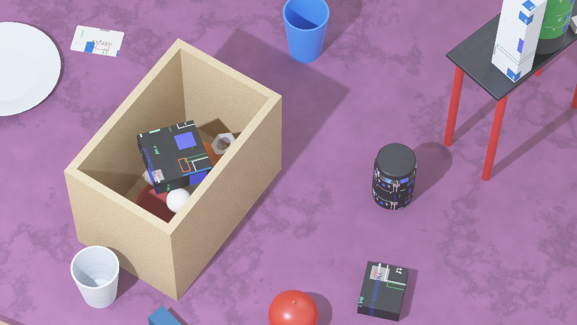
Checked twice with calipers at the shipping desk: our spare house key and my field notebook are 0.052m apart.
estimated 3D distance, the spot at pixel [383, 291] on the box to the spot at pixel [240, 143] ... 0.3m.
